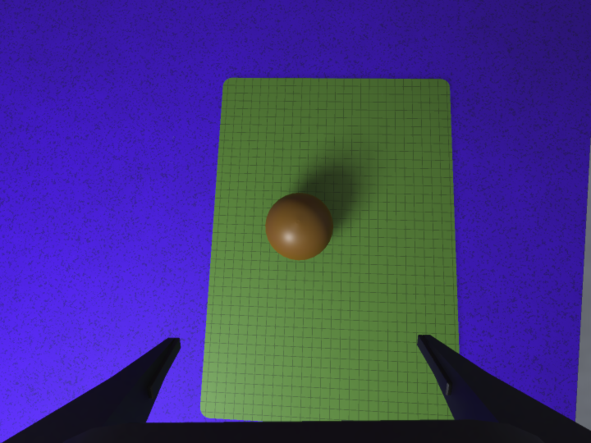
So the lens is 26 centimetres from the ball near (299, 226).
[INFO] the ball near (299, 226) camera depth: 26 centimetres
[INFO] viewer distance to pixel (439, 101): 33 centimetres
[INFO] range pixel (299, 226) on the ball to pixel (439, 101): 21 centimetres
